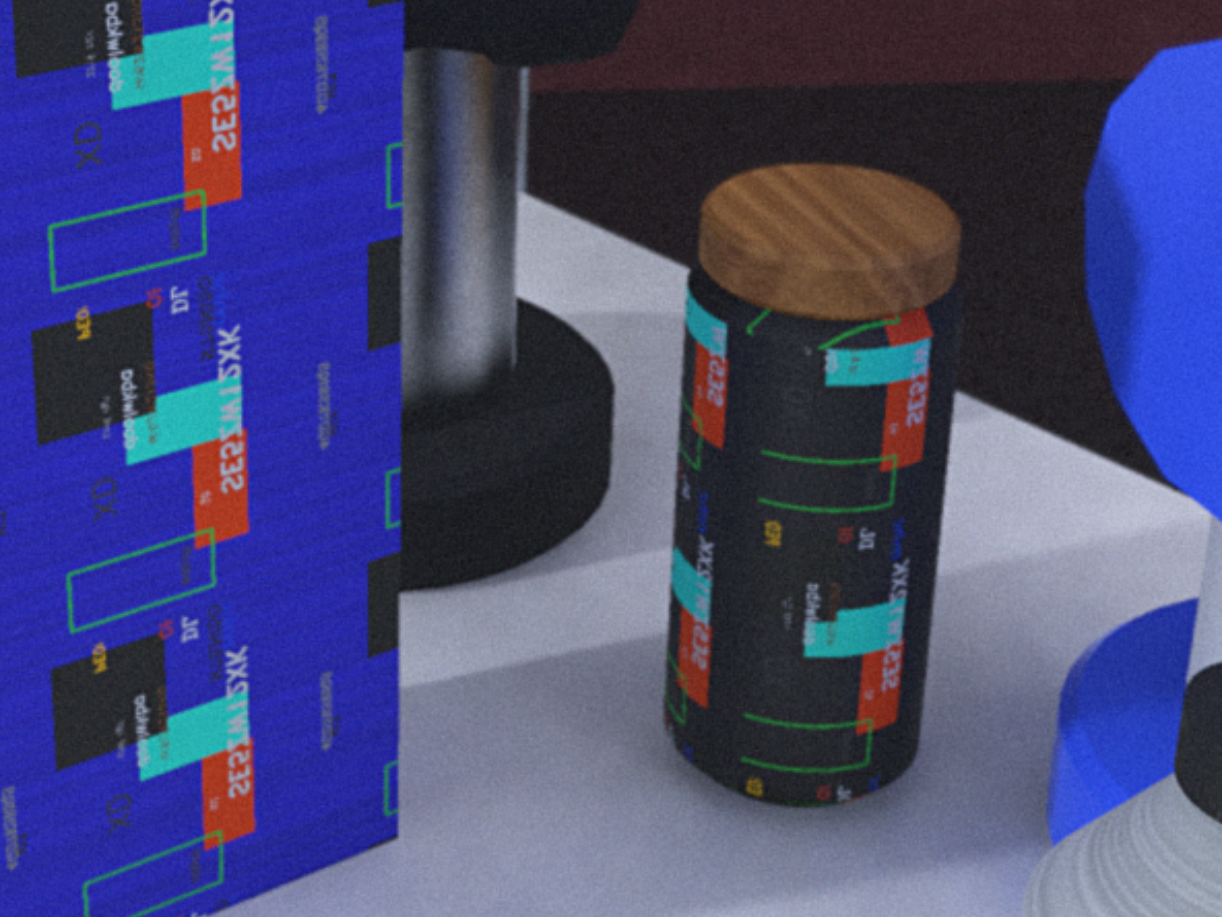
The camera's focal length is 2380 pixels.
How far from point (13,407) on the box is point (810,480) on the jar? It comes to 18.3 centimeters.
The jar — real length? Probably 15.2 centimeters.
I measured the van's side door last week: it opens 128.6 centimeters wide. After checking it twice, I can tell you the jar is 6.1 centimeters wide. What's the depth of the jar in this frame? It's 53.7 centimeters away.
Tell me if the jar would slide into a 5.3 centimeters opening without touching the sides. no
